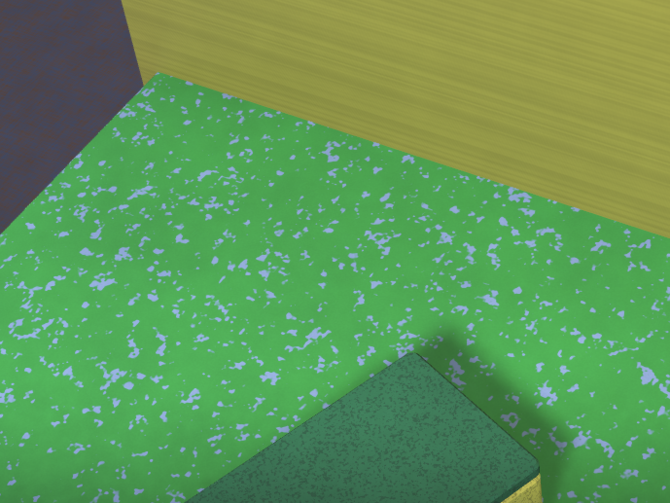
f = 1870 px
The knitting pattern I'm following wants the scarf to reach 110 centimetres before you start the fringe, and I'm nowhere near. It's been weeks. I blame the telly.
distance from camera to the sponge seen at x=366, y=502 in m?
0.657 meters

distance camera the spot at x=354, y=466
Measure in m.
0.669 meters

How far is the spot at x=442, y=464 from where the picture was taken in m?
0.665 meters

